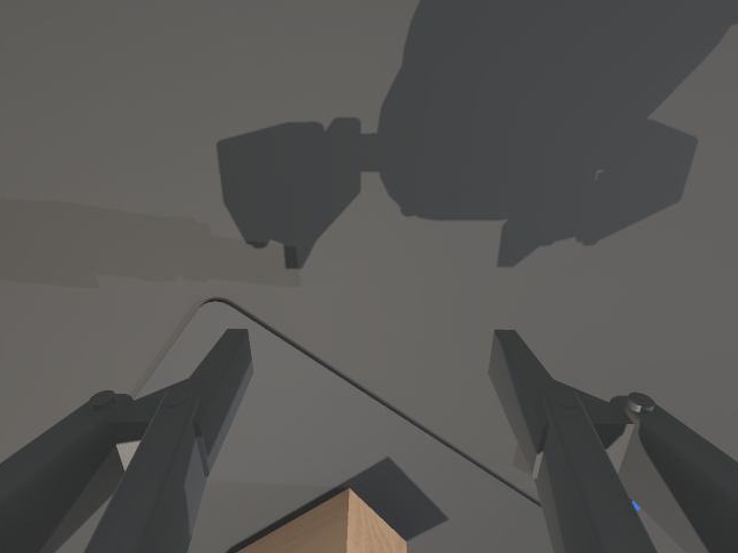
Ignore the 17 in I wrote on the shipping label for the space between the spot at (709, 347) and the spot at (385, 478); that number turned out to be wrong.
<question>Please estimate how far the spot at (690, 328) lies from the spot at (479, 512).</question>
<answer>5 in.</answer>
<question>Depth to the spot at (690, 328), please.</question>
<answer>6 in.</answer>
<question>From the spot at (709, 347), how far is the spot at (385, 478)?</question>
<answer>6 in.</answer>
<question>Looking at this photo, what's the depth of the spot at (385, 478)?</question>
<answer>7 in.</answer>
